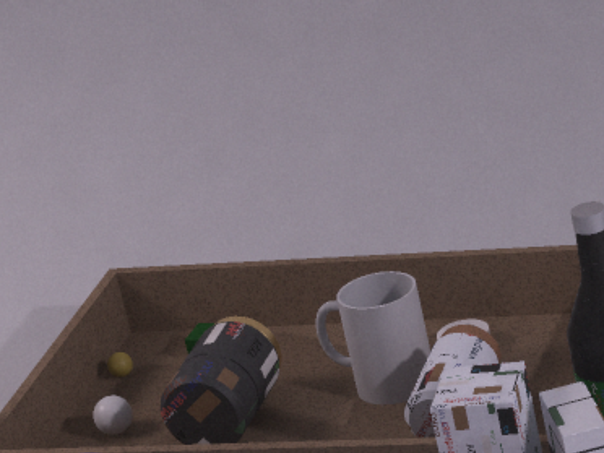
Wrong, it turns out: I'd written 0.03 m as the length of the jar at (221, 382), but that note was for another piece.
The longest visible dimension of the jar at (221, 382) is 0.15 m.
